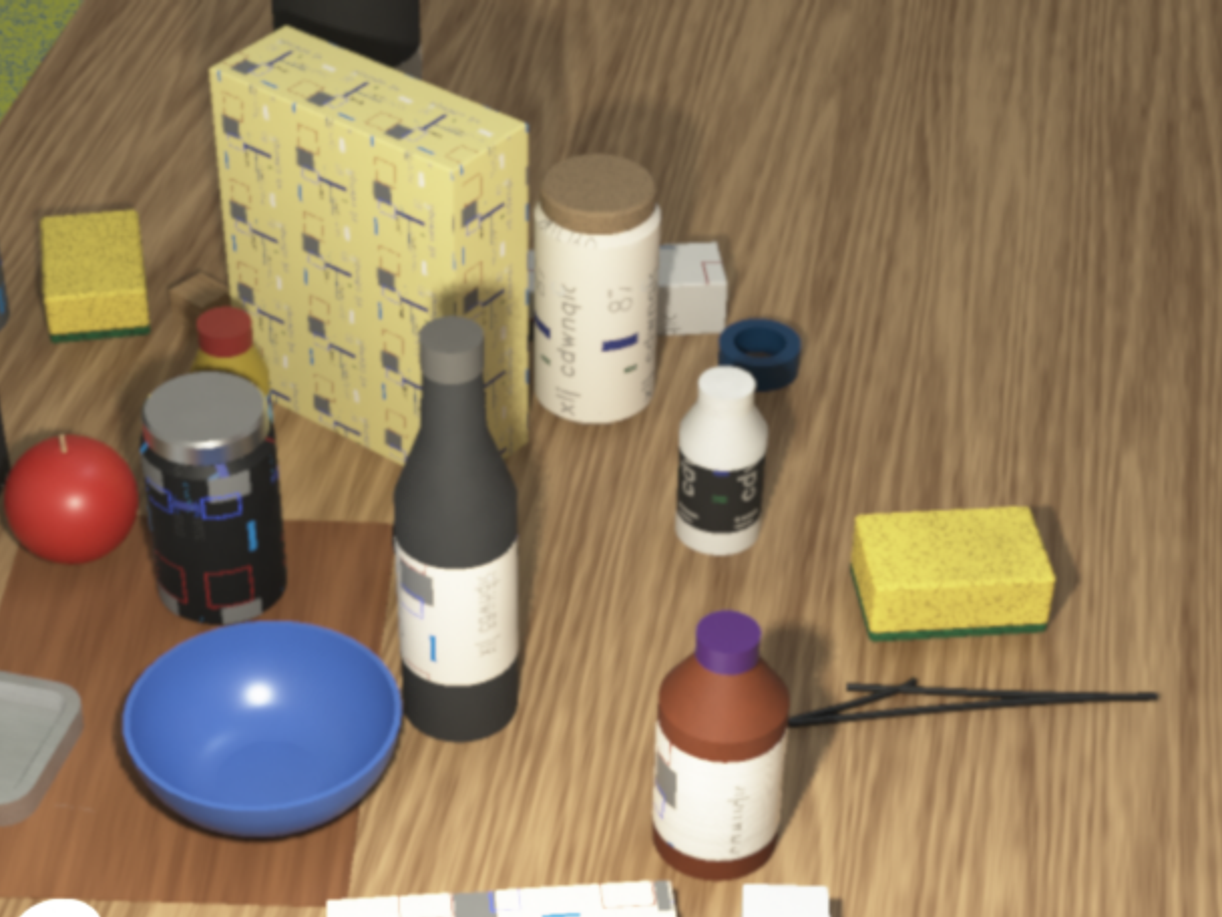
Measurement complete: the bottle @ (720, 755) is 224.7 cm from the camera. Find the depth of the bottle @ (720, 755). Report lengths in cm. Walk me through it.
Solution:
Distance = 224.7 cm (as stated)
Answer: 224.7 cm
